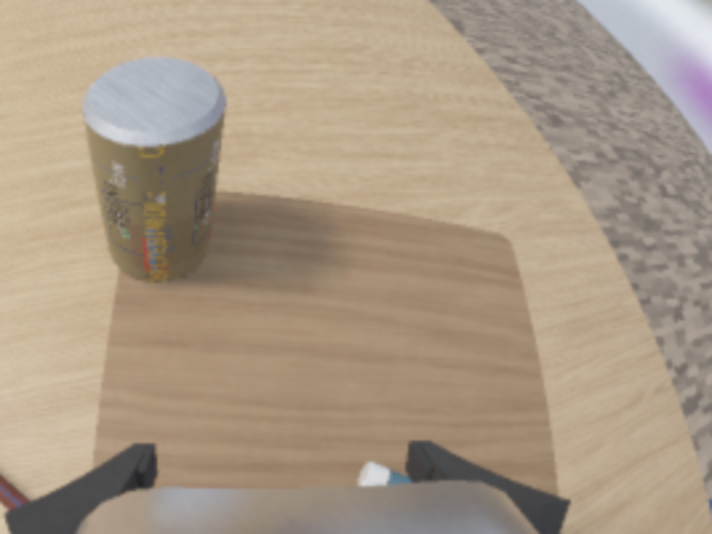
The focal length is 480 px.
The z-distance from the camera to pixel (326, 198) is 36 centimeters.
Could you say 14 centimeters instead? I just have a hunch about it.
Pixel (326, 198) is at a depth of 36 centimeters.
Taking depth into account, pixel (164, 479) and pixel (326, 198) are 22 centimeters apart.
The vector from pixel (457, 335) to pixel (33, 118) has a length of 37 centimeters.
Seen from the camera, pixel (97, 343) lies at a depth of 24 centimeters.
